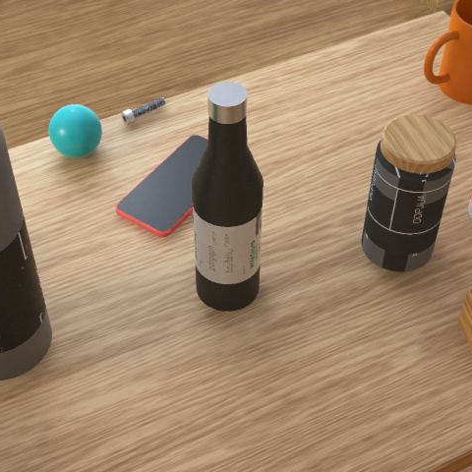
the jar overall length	152 millimeters
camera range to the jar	772 millimeters
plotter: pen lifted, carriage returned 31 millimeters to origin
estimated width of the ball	54 millimeters
